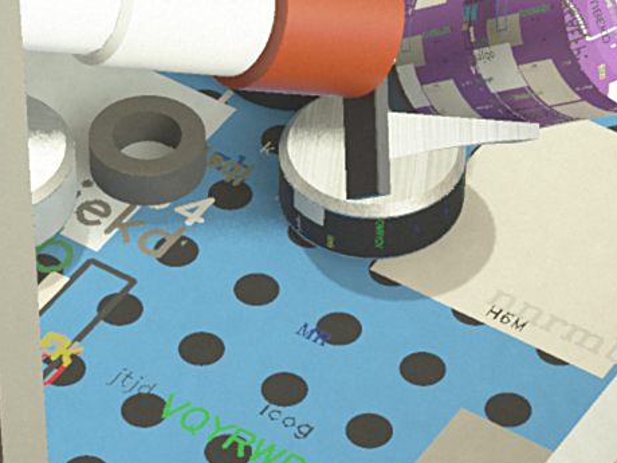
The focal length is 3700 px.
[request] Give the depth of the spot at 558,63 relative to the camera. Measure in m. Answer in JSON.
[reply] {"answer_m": 1.35}
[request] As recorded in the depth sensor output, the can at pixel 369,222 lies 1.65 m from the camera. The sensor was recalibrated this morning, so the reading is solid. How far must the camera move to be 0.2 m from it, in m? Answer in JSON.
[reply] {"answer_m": 1.45}
